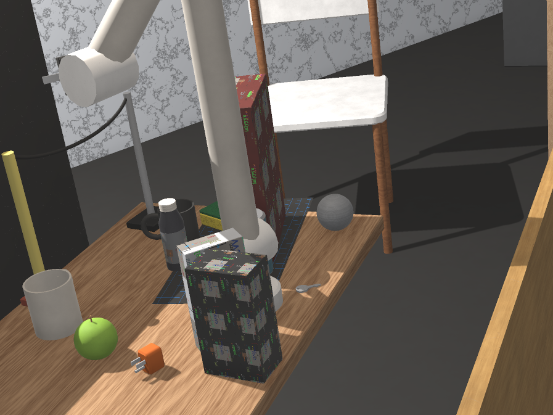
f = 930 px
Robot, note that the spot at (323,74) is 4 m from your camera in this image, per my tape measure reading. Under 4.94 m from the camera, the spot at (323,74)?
Yes
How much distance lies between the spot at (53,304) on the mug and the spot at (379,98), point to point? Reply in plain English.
I get 1.37 m.
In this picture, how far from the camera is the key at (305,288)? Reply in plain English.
Depth: 1.29 m.
